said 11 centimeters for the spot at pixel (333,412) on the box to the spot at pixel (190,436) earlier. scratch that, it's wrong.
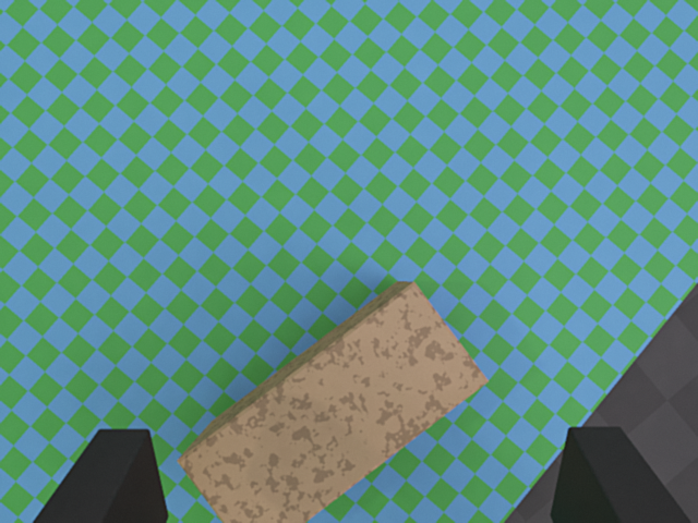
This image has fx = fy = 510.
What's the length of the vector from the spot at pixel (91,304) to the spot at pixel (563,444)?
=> Approximately 16.1 centimeters
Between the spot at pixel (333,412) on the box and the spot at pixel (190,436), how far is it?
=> Approximately 6.3 centimeters
